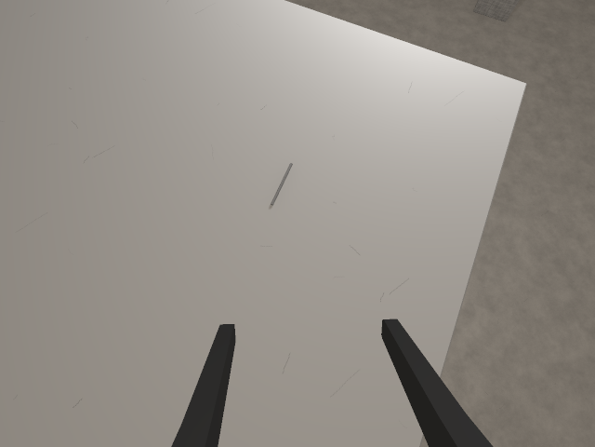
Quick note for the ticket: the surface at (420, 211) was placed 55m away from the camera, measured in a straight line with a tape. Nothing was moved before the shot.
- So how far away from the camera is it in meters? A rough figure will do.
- I think there's been a mix-up: it looks like 0.4m, not 55m.
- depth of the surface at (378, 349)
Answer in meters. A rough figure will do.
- Close to 0.35m.
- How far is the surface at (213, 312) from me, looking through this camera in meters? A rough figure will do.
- That's 0.35m.
